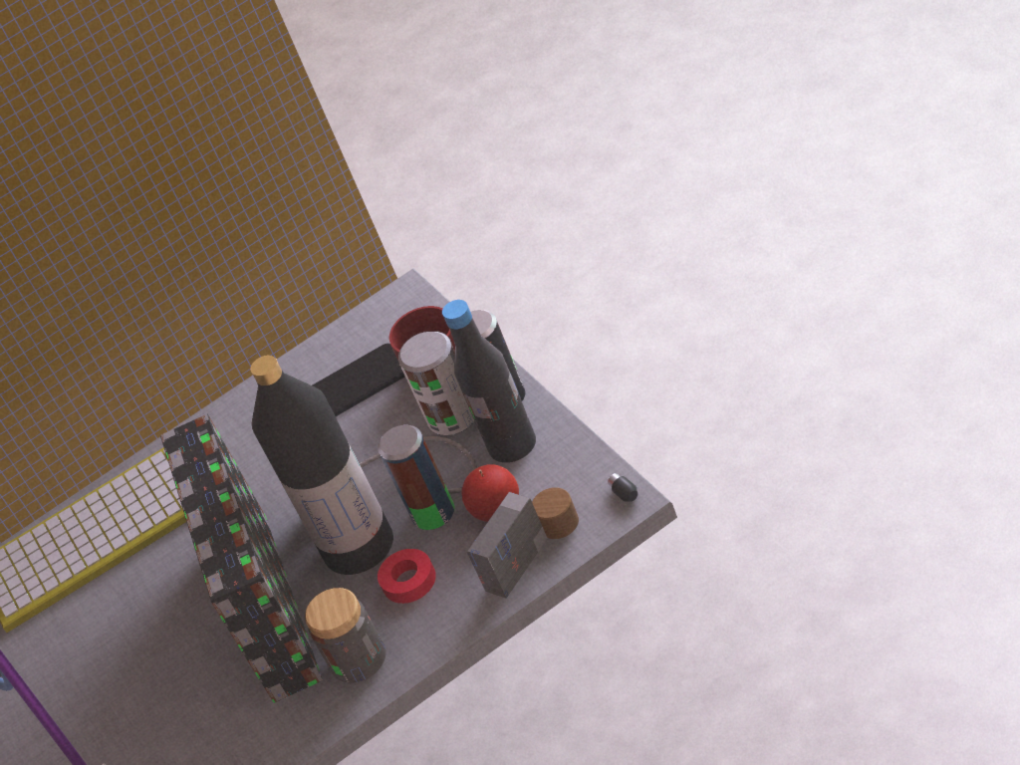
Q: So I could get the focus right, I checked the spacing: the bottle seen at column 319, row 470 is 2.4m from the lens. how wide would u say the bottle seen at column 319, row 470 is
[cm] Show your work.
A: Depth = 240.0 cm (from the question)
Edges: (280, 480), (348, 446)
Span in the image = sqrt((348 - 280)**2 + (480 - 446)**2) = 76 px
Focal length ~ 2120 px
True span = depth * span in the image / focal length = 240.0 * 76 / 2120 = 8.6 cm
